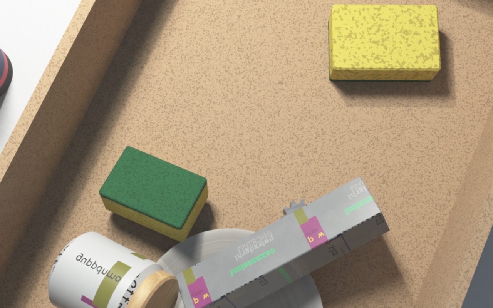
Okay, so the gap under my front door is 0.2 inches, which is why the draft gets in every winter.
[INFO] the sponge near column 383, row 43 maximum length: 4.2 inches.
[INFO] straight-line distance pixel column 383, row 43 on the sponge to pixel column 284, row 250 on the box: 9 inches.
